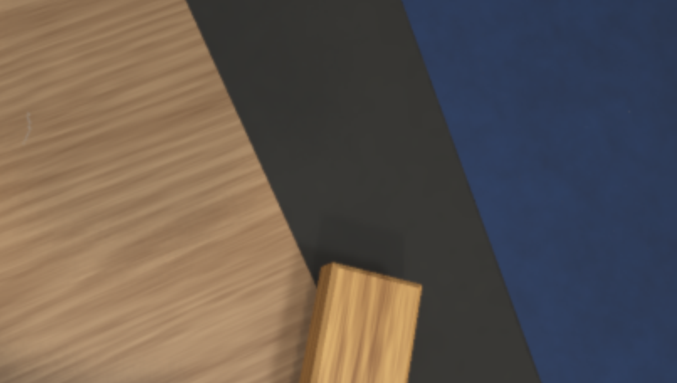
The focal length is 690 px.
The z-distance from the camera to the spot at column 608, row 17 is 124.6 centimeters.
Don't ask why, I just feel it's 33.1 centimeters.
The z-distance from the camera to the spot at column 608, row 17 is 124.6 centimeters.
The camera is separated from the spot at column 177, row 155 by 18.2 centimeters.
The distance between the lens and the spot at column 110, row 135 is 17.7 centimeters.
